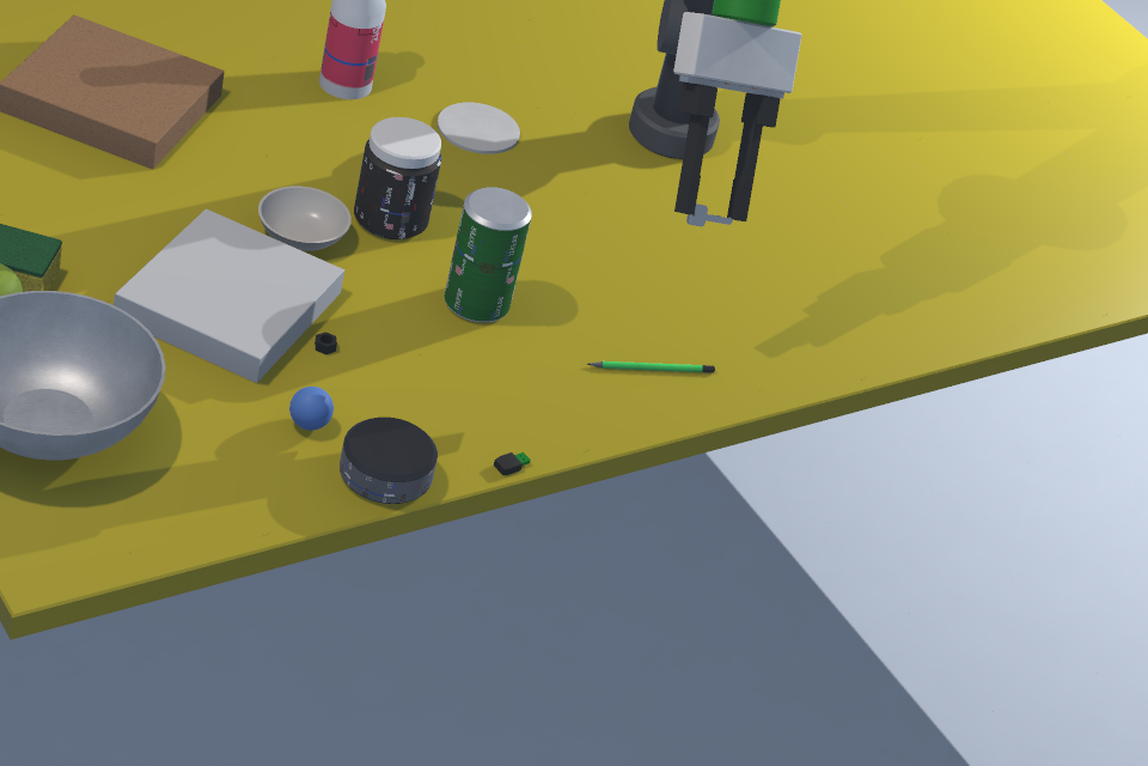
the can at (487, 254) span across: 0.06 m
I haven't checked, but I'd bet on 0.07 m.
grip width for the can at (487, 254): 0.06 m
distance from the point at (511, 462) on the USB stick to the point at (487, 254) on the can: 0.22 m
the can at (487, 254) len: 0.13 m
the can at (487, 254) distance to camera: 2.36 m
